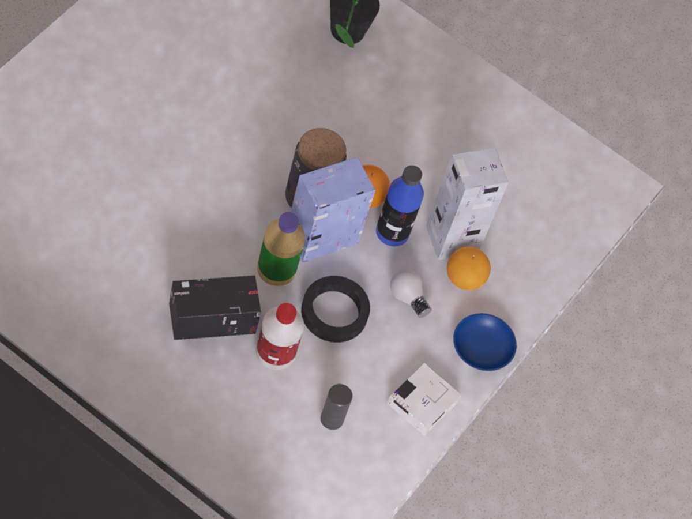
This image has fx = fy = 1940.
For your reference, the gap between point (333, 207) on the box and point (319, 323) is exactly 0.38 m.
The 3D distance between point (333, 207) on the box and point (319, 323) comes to 0.38 m.
